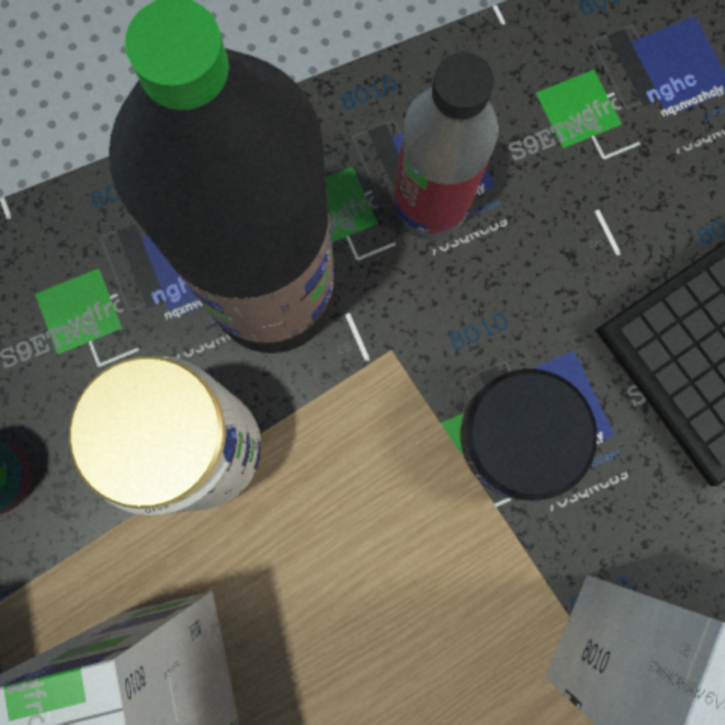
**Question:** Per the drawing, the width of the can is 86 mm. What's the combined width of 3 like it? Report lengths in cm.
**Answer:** 25.8

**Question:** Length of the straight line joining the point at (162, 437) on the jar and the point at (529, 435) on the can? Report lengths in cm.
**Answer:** 23.4

